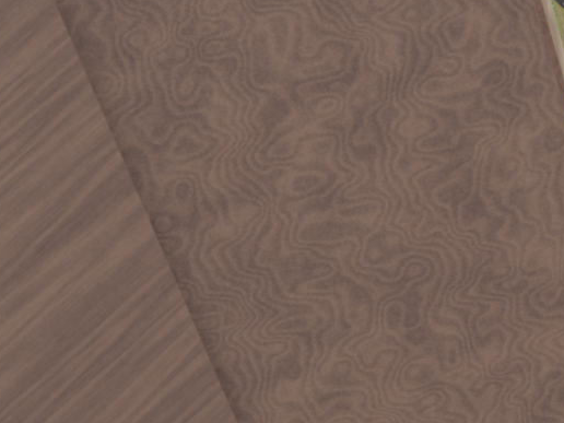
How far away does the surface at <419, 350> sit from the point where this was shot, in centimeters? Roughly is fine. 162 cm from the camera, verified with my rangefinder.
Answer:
I'll go with the given 162 cm.
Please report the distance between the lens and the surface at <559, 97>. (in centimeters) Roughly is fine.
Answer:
The camera is 153 cm from the surface at <559, 97>.
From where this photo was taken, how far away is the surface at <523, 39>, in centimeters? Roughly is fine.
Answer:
That's 150 cm.
